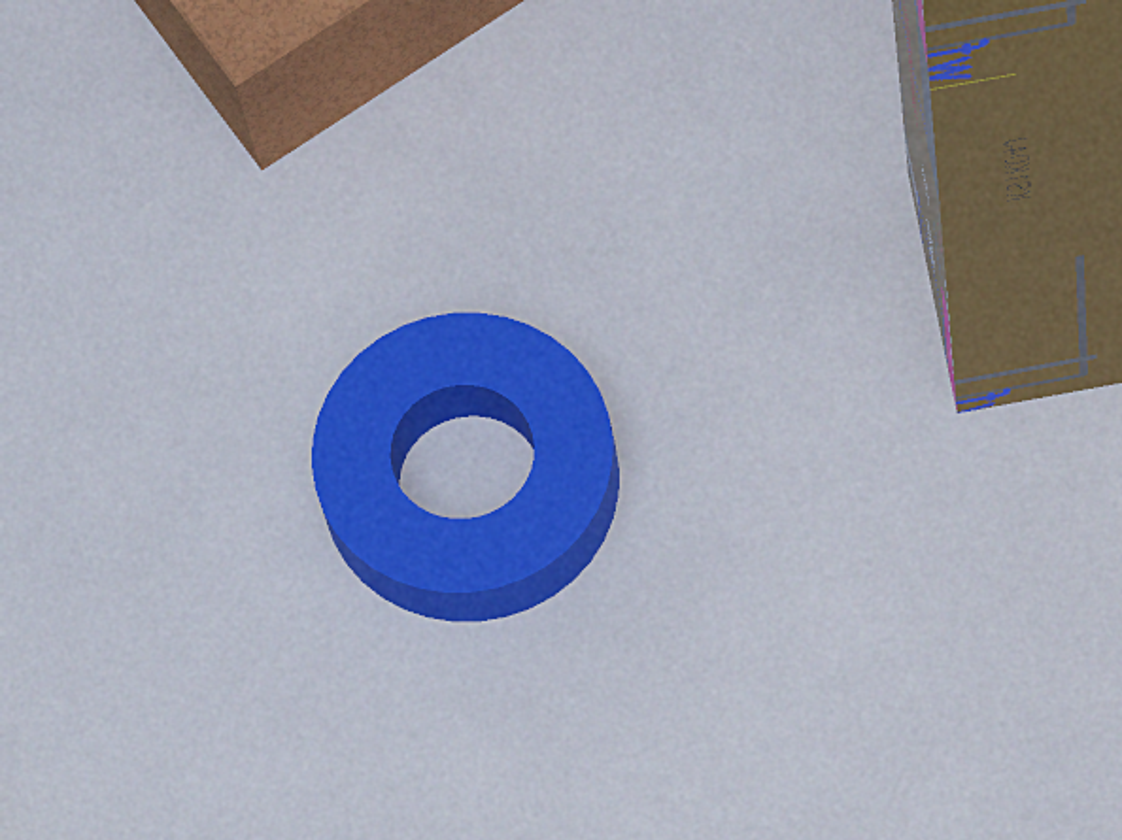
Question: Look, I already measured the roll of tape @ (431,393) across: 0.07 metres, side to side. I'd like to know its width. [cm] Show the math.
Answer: Physical size = 7.0 cm (your figure)
There's nothing to calculate: the width is 7.0 cm.
